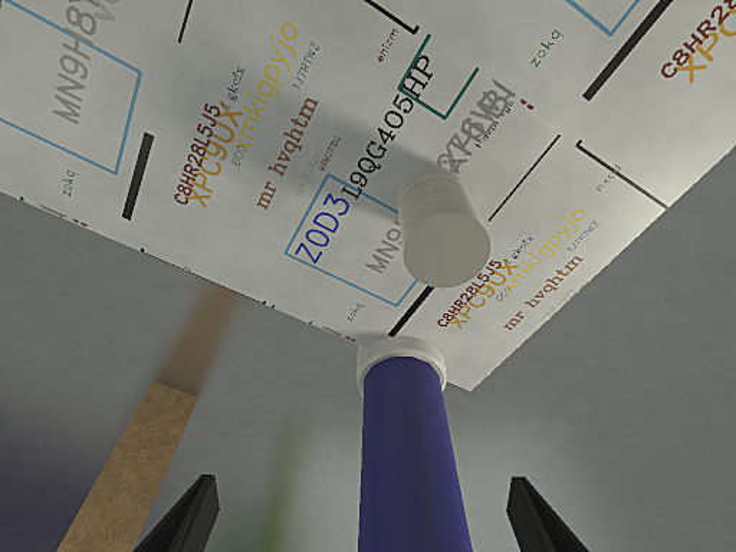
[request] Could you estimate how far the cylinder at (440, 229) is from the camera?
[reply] 25.1 cm
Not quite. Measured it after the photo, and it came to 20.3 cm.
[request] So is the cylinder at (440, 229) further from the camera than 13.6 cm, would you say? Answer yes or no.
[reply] Yes
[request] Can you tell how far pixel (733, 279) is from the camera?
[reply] 92.8 cm
